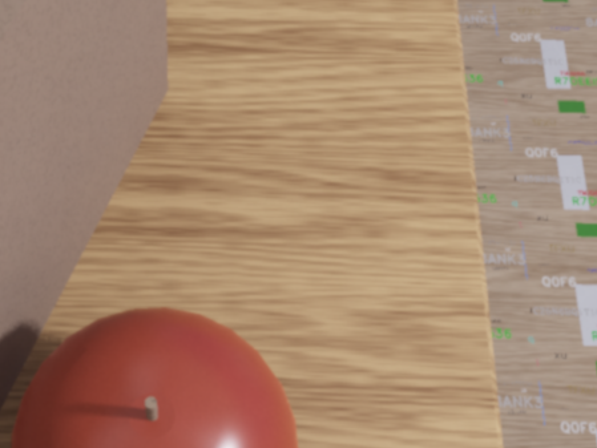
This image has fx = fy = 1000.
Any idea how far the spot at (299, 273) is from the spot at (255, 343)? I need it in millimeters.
A string stretched from the spot at (299, 273) to the spot at (255, 343) would measure 26 mm.
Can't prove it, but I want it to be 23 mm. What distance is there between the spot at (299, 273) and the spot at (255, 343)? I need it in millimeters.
A string stretched from the spot at (299, 273) to the spot at (255, 343) would measure 26 mm.
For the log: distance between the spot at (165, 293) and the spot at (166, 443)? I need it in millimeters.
Going straight from the spot at (165, 293) to the spot at (166, 443) covers 88 mm.
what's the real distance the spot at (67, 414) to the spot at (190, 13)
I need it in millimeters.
A string stretched from the spot at (67, 414) to the spot at (190, 13) would measure 168 mm.
